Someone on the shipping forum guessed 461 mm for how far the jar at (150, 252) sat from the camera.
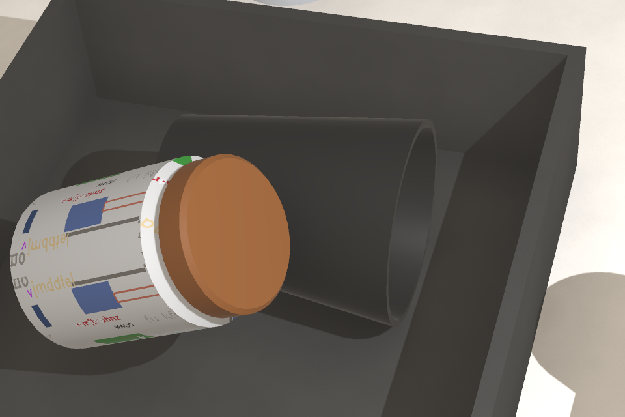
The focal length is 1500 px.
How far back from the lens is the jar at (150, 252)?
~568 mm
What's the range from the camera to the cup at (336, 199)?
~619 mm
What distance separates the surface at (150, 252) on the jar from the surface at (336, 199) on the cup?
~90 mm
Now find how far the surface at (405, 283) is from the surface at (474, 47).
~114 mm
